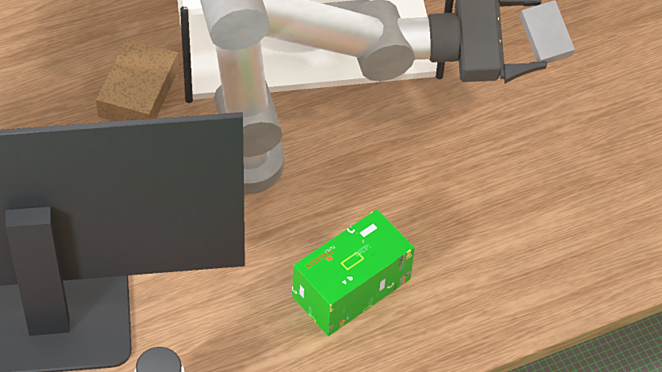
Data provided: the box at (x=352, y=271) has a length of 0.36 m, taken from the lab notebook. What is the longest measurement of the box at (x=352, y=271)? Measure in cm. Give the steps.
Real size ≈ 36.0 cm, as given
There's nothing to calculate: the length is 36.0 cm.
